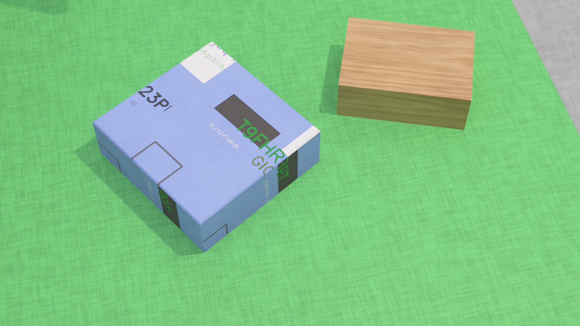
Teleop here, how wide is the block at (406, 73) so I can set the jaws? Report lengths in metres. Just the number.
0.072
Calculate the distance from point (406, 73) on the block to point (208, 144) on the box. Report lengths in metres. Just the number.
0.117
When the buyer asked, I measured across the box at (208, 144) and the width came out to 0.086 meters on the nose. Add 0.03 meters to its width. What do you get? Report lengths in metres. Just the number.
0.116
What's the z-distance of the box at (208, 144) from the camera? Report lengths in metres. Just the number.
0.493
